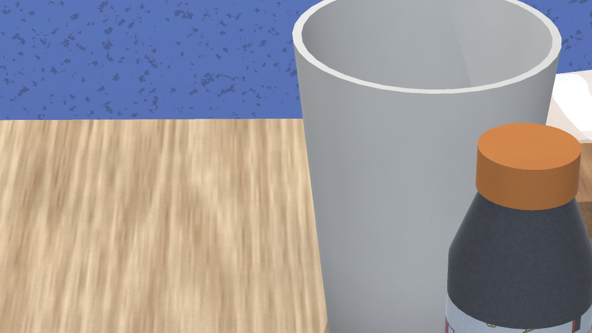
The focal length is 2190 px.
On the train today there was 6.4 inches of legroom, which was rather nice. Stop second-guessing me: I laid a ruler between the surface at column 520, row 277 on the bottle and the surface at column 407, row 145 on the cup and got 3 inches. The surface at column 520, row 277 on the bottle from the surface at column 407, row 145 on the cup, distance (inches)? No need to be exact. 3 inches
